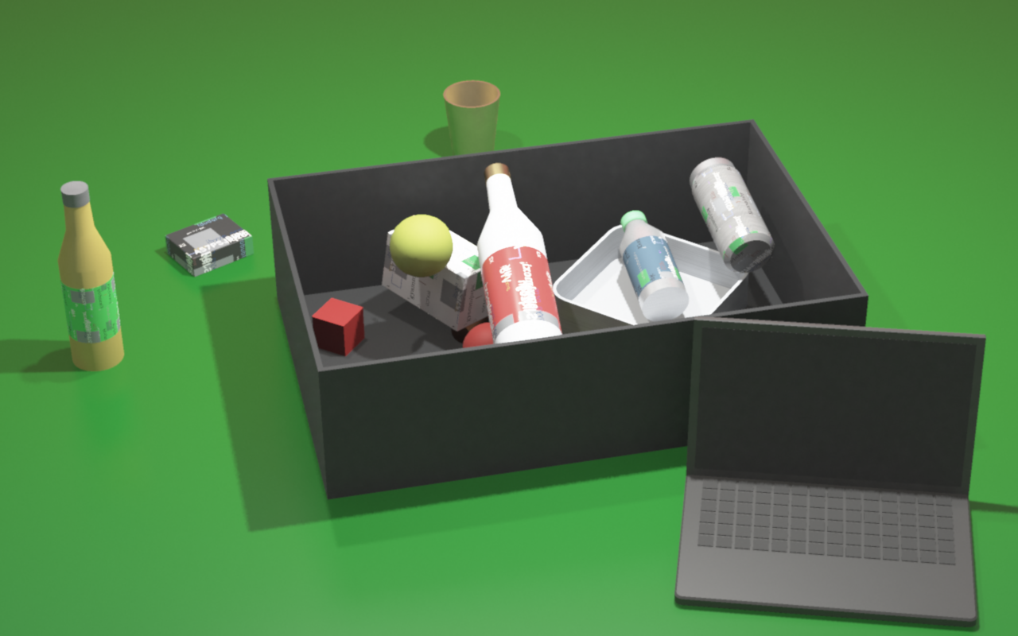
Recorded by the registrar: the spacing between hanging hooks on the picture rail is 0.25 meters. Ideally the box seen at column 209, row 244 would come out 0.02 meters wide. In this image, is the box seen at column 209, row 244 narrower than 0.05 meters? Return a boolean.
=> false
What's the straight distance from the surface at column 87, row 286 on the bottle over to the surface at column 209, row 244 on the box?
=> 0.27 meters
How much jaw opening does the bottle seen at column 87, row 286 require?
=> 0.06 meters
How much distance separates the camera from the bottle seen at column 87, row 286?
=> 2.49 meters
